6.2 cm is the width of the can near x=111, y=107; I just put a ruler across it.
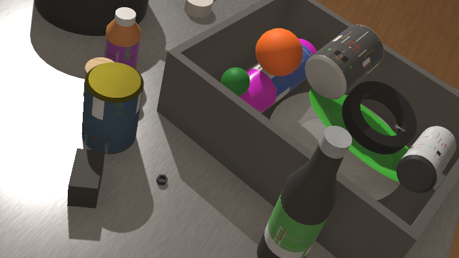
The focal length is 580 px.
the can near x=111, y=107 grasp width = 6.2 cm
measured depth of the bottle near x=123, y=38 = 74.7 cm
